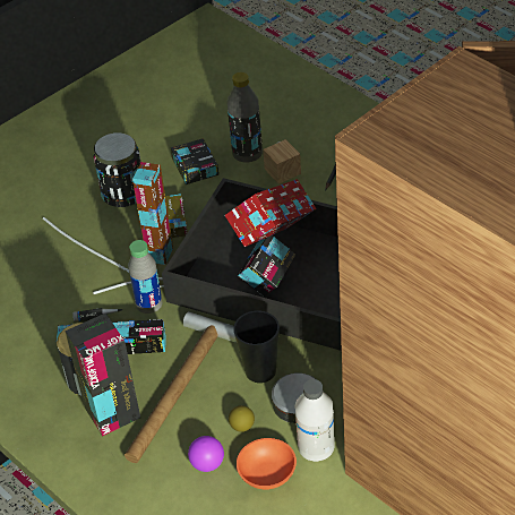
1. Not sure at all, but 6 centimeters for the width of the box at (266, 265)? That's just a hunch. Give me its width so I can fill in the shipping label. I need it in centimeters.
7 centimeters
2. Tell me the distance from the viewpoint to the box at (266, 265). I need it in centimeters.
240 centimeters
